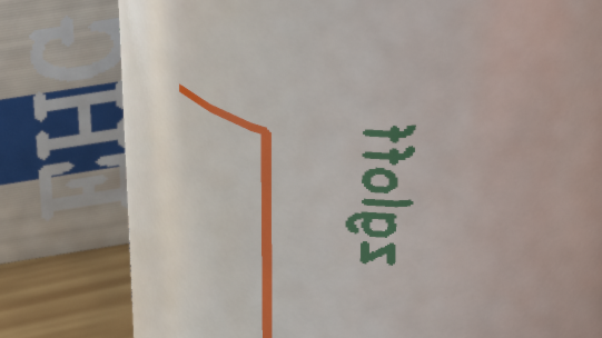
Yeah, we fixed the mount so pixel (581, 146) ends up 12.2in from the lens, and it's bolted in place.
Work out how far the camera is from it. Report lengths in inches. 12.2
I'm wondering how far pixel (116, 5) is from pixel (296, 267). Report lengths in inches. 3
